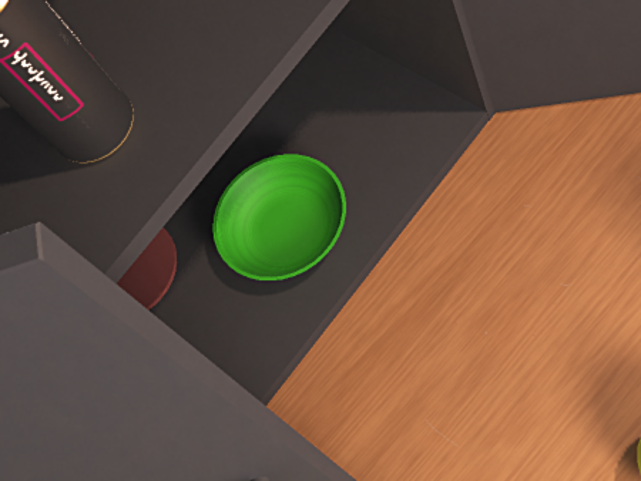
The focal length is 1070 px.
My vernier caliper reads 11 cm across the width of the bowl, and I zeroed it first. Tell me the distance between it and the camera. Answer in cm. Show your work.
Real size = 11.0 cm (from the question)
Edges: (230, 266), (328, 168)
Size in pixels = sqrt((328 - 230)**2 + (266 - 168)**2) = 139 px
Depth = focal length * real size / size in pixels = 1070 * 11.0 / 139 = 84.7 cm
